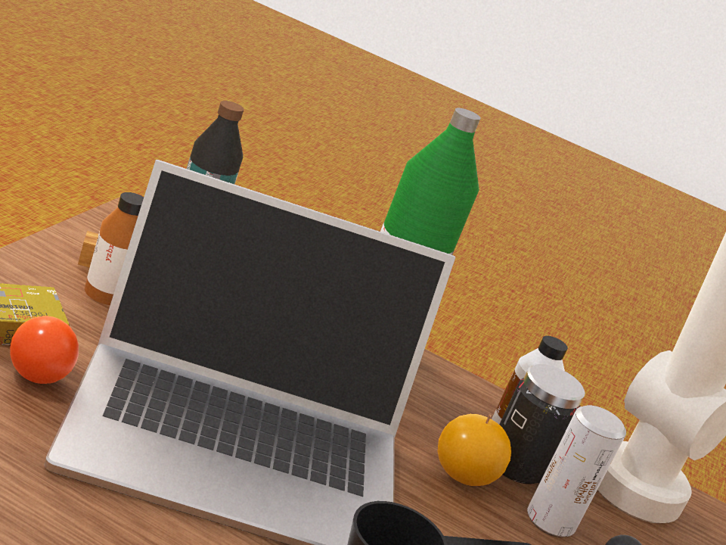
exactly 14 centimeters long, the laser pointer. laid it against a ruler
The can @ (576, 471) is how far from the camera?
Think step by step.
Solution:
True size ≈ 14.0 cm
Opposite edges: (546, 532), (607, 410)
Apparent size = sqrt((607 - 546)^2 + (532 - 410)^2) = 136 px
Focal length ≈ 1220 px
Depth = focal length * true size / apparent size = 1220 * 14.0 / 136 = 125.6 cm
